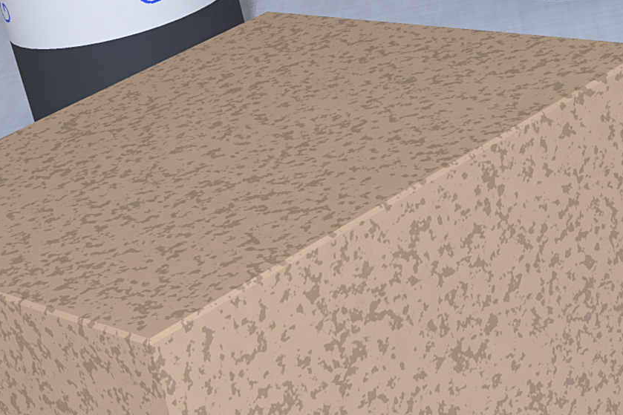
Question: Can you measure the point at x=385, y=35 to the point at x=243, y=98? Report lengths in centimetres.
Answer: Approx. 4 cm.

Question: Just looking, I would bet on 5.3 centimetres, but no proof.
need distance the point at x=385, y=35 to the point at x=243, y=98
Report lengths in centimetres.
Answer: Approx. 4 cm.

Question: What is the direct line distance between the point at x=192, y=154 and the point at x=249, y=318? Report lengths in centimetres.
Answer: Approx. 7.4 cm.

